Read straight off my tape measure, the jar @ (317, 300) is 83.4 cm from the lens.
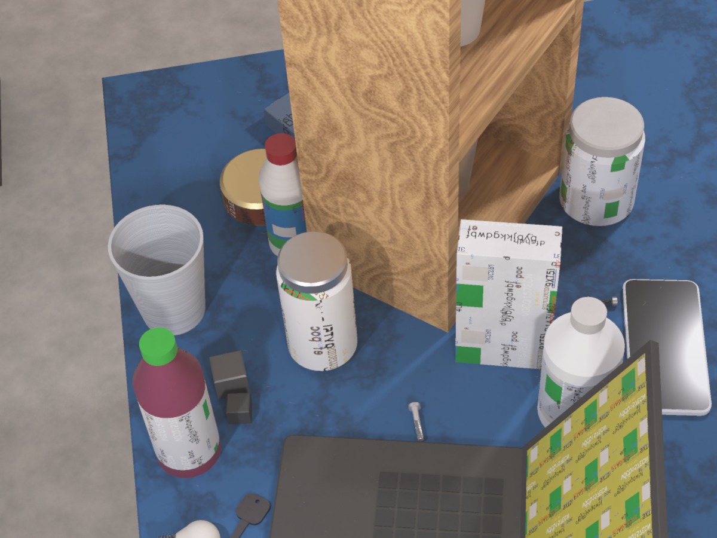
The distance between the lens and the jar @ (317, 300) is 83.4 cm.
